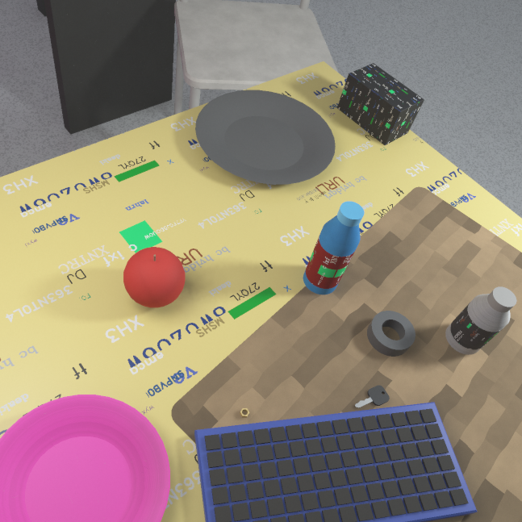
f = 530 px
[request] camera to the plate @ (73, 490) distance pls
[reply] 55.1 cm
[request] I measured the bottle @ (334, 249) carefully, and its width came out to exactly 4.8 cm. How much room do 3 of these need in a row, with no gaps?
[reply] 14.4 cm
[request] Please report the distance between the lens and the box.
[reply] 91.7 cm
